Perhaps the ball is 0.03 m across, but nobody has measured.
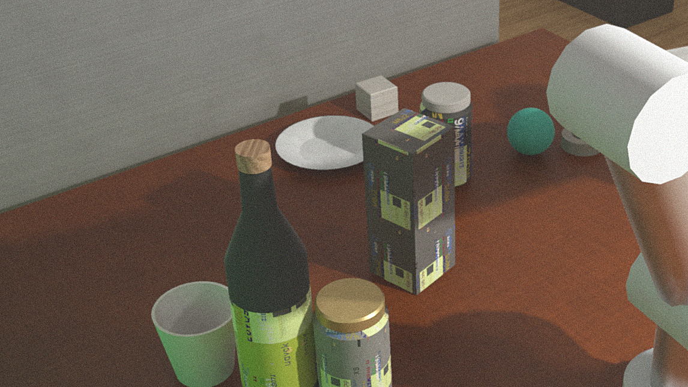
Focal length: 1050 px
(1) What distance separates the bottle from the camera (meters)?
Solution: 0.93 m
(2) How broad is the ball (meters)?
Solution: 0.06 m
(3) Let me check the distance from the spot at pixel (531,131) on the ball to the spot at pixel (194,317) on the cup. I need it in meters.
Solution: 0.54 m
